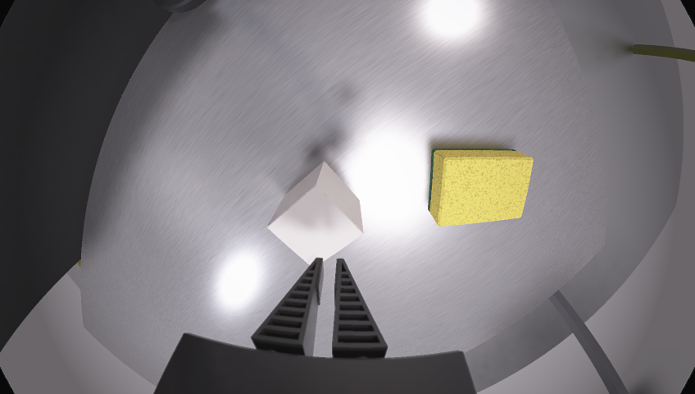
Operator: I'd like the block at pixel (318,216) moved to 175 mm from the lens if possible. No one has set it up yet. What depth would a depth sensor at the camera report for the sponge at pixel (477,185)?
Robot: 191 mm
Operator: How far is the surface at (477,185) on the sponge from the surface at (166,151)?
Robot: 318 mm
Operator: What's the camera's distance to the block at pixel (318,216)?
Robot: 172 mm
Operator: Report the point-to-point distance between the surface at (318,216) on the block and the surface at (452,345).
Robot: 380 mm
